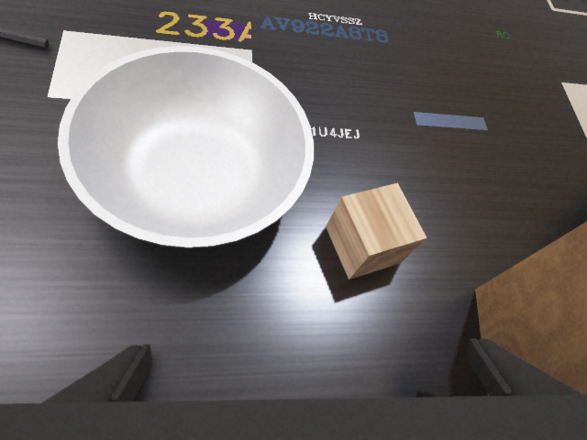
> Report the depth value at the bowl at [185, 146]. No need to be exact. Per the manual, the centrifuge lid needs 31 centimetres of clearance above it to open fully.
~18 centimetres
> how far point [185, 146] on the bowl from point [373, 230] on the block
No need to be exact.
~8 centimetres
